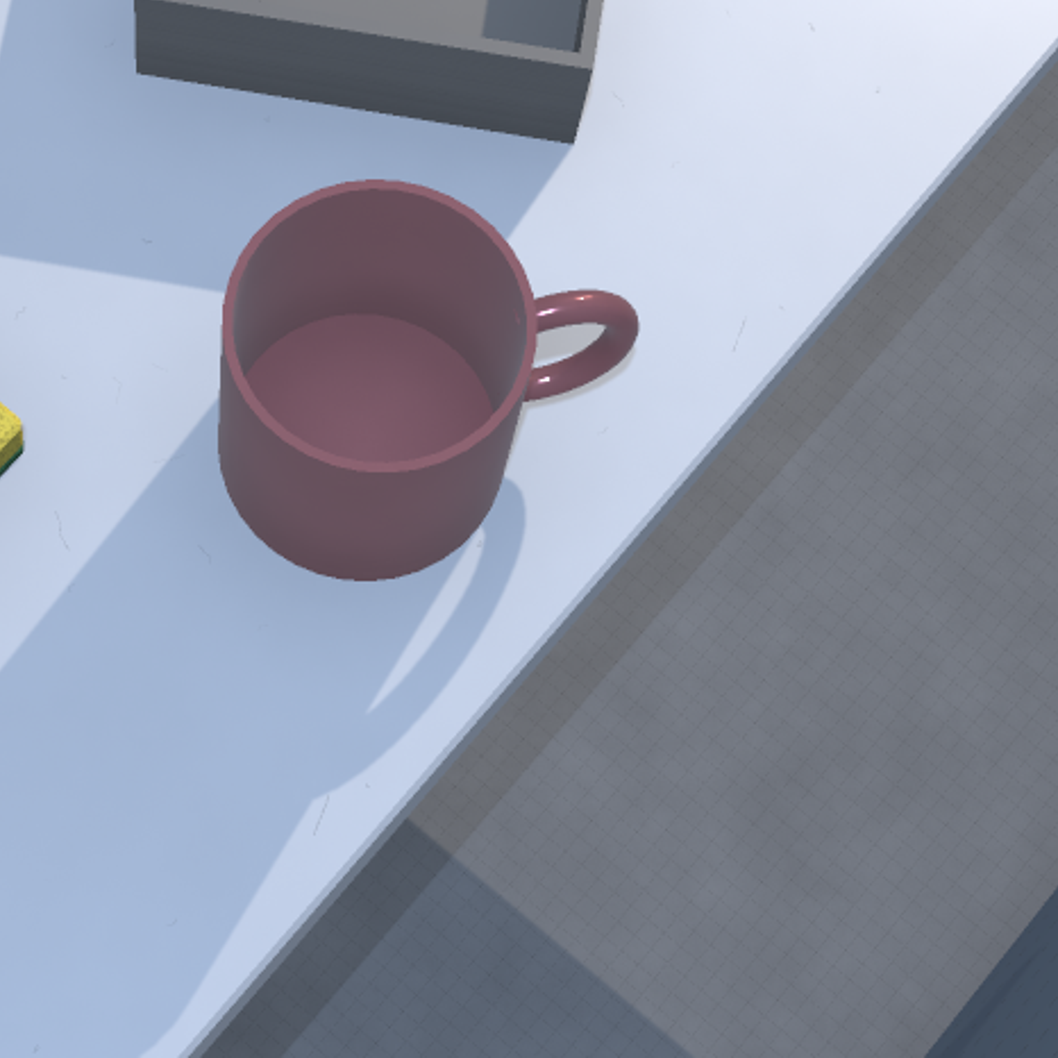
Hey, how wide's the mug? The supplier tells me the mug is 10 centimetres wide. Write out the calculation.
True span = 10.0 cm (from the question)
So the width is 10.0 cm.
